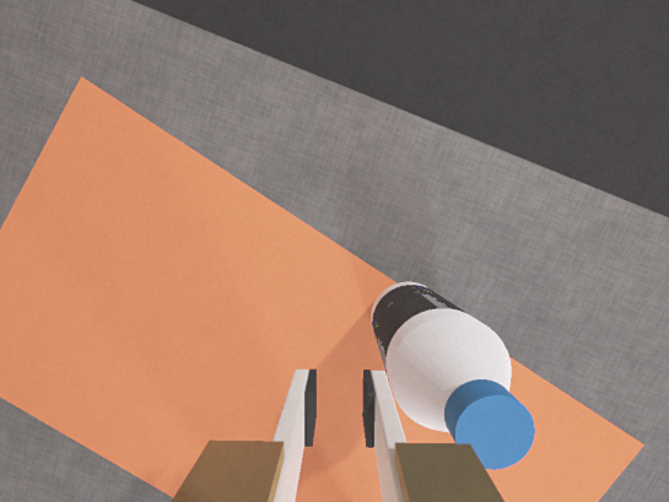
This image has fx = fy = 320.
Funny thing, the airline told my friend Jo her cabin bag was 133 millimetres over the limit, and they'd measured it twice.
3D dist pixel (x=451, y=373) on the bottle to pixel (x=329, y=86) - 235 millimetres
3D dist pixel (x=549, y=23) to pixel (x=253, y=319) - 1480 millimetres
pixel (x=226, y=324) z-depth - 279 millimetres
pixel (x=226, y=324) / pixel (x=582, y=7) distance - 1588 millimetres
